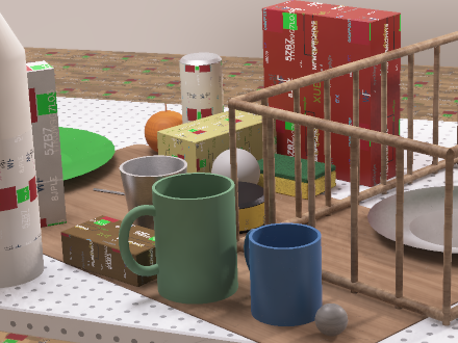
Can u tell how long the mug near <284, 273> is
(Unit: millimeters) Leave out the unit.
100

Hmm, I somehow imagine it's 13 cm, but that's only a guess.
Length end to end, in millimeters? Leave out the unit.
100

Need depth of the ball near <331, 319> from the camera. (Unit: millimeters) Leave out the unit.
1156

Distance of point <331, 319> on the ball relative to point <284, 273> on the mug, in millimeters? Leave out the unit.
60

